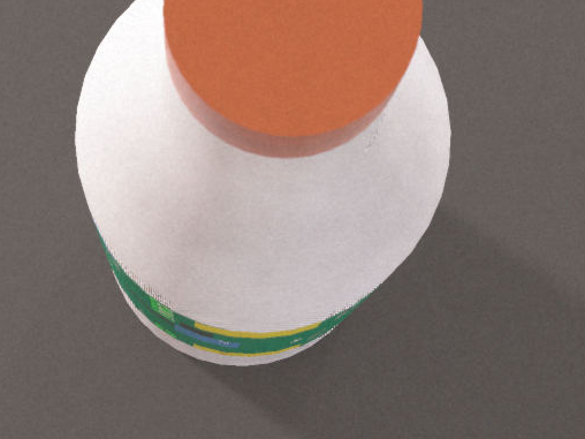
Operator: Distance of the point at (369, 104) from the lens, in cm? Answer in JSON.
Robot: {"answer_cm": 24}
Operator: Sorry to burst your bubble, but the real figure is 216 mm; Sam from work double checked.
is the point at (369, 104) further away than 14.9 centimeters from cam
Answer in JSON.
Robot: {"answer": true}
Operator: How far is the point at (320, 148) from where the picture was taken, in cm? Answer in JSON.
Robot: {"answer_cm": 22.6}
